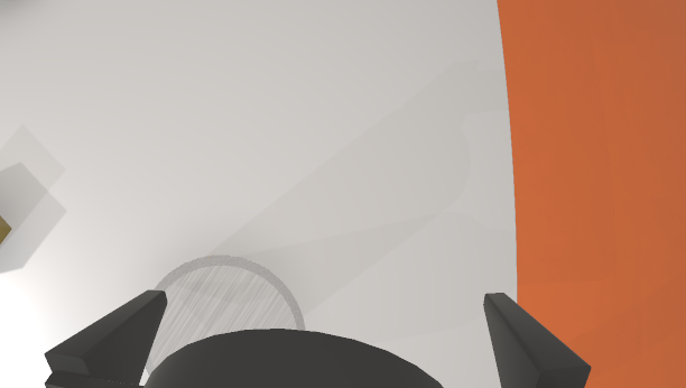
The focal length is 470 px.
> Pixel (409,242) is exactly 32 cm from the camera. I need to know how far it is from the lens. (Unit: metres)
0.32 m.
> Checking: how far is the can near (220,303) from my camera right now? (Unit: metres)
0.166 m.
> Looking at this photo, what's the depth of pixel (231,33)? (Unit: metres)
0.309 m.
